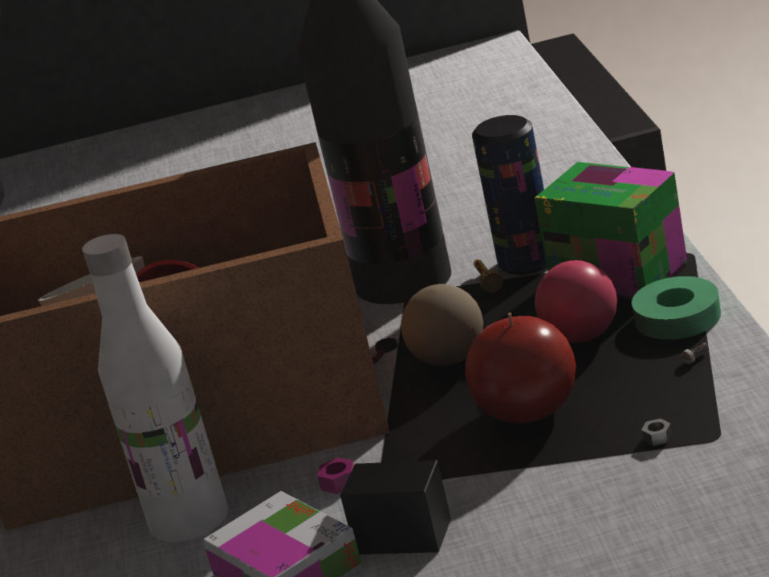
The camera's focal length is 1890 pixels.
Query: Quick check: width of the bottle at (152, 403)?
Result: about 6 centimeters
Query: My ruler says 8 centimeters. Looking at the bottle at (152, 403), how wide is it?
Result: 8 centimeters
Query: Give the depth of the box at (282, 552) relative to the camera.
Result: about 176 centimeters
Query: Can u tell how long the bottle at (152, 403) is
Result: about 32 centimeters
